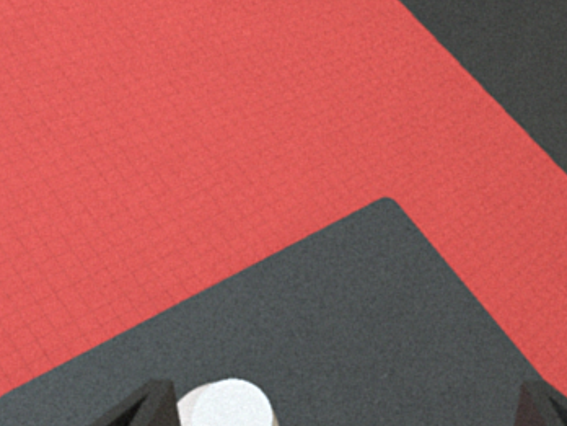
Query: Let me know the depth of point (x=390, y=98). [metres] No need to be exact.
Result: About 0.51m.
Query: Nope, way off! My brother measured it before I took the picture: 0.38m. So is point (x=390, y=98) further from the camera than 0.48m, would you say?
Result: No.
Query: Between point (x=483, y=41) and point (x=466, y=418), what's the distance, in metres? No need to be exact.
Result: About 1.59m.
